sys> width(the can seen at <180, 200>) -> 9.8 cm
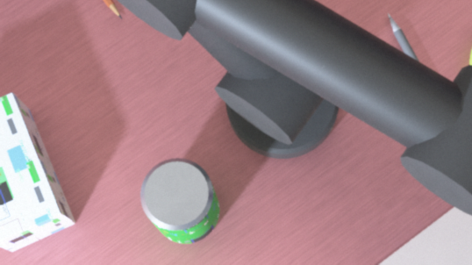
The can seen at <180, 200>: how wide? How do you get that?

True span = 9.8 cm (from the question)
There's nothing to calculate: the width is 9.8 cm.
